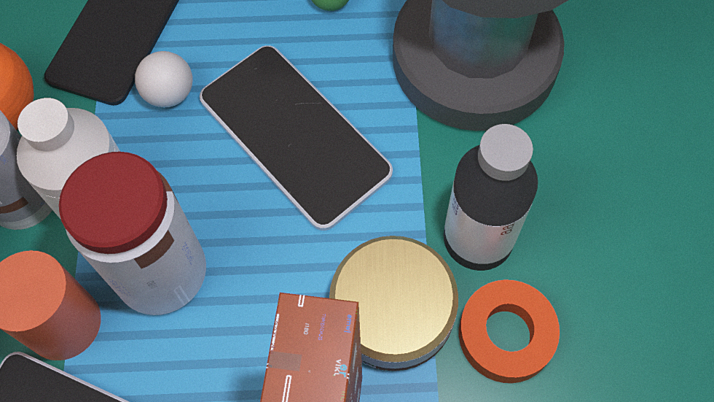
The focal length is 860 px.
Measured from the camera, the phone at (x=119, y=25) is 27.3 inches away.
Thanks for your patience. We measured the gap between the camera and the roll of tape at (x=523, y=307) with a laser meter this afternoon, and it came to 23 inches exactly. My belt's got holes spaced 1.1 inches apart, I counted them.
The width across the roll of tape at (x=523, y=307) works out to 2.6 inches.
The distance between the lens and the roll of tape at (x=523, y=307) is 23 inches.
